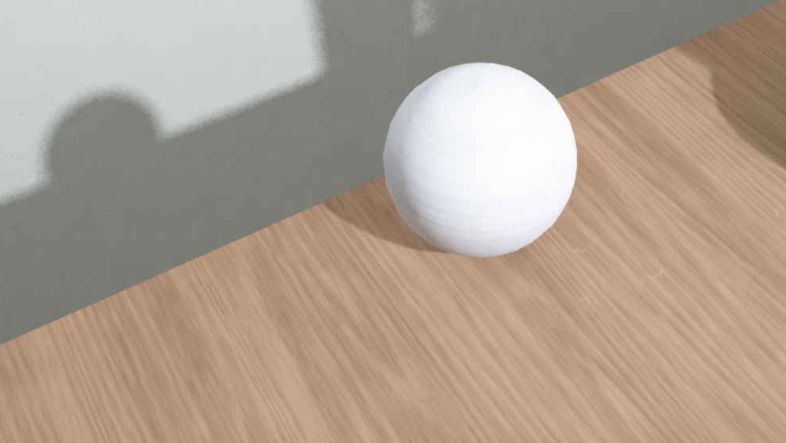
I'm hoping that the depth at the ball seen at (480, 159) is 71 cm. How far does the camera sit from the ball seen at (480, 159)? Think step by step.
Physical span ≈ 6.4 cm
Endpoints: (399, 214), (560, 106)
Span in the image = √((560 − 399)² + (214 − 106)²) = 194 px
Focal length ≈ 910 px
Depth = focal length × physical span ÷ span in the image = 910 × 6.4 ÷ 194 = 30.0 cm
